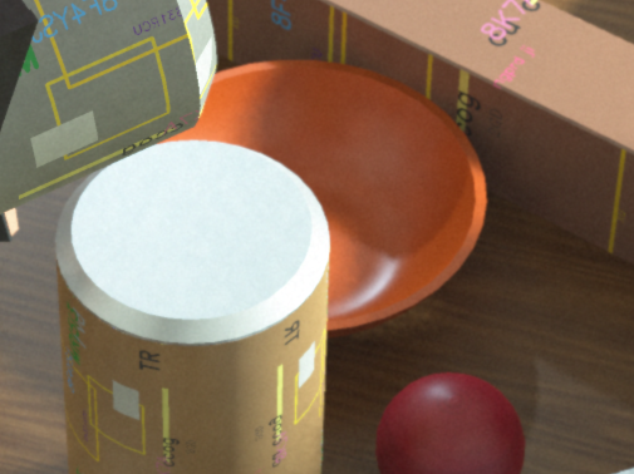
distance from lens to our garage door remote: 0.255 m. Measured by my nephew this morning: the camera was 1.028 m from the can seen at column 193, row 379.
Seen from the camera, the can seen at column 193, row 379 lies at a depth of 1.028 m.
